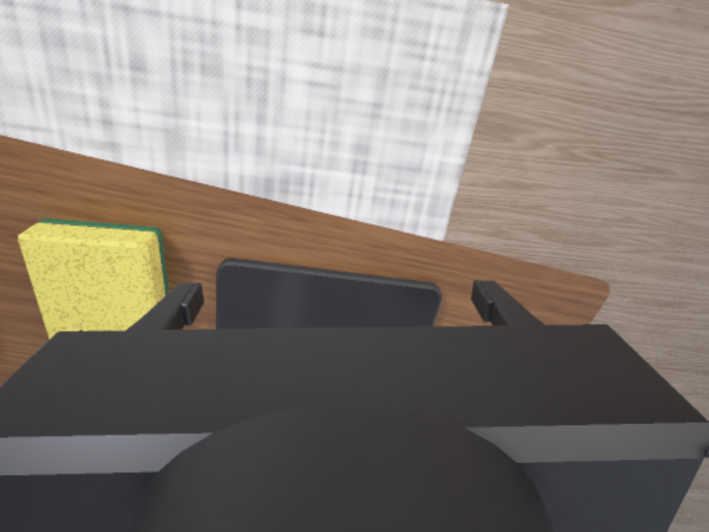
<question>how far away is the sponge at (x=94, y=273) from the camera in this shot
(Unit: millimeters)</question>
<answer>240</answer>
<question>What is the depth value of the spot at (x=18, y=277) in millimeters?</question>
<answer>267</answer>
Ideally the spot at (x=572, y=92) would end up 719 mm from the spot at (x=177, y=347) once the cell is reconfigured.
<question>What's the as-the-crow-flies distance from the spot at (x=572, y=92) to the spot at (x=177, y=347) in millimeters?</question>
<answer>1251</answer>
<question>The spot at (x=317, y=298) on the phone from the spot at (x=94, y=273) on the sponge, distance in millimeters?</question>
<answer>129</answer>
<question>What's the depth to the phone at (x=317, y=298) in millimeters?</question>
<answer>274</answer>
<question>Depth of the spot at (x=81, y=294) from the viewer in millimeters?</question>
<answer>247</answer>
